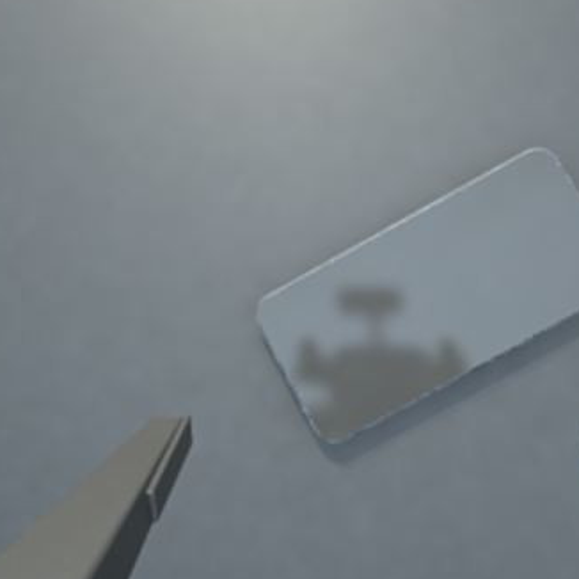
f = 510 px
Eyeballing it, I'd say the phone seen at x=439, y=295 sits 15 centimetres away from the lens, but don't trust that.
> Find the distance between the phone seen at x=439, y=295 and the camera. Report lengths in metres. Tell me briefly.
Estimated at 0.209 m.
